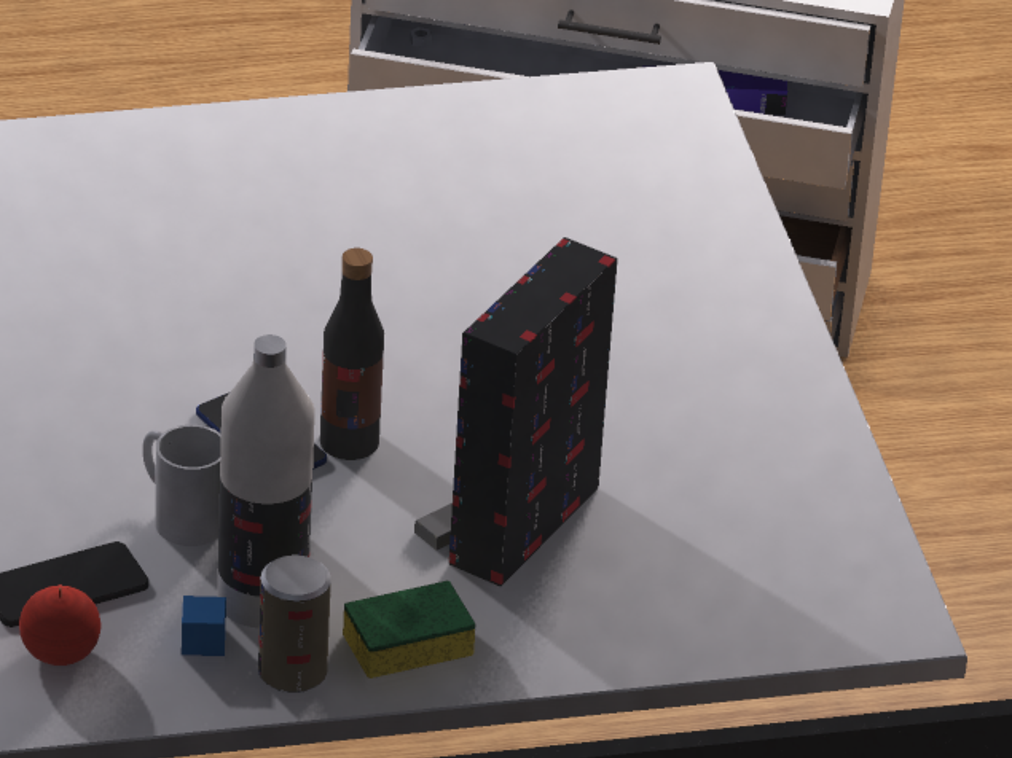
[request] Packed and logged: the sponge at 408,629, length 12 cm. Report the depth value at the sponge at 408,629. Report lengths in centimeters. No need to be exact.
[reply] Approximately 496 cm.
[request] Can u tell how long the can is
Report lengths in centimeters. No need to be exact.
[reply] Approximately 13 cm.
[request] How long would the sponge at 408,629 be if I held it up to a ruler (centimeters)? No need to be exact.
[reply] 12 cm.
